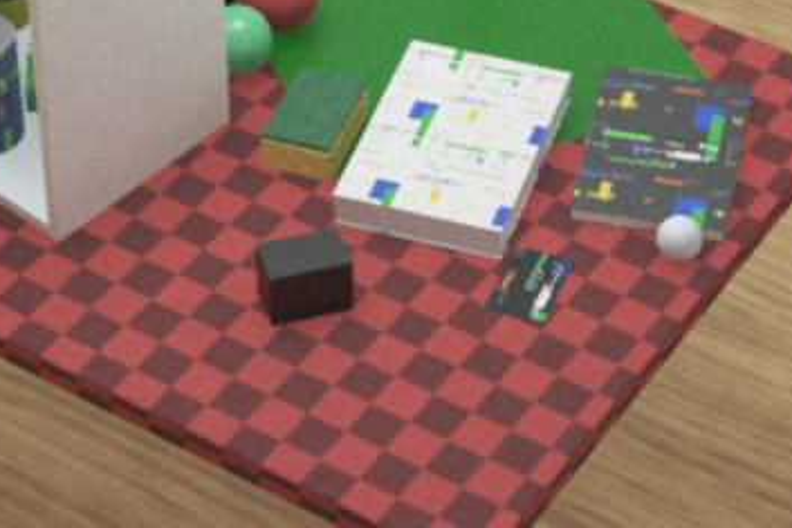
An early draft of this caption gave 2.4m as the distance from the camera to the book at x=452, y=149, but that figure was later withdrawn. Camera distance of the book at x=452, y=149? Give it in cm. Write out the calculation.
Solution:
Physical span ≈ 16.2 cm
Opposite edges: (375, 114), (533, 183)
Span in pixels = √((533 - 375)² + (183 - 114)²) = 172 px
Focal length ≈ 2950 px
Depth = focal length × physical span / span in pixels = 2950 × 16.2 / 172 = 277.8 cm
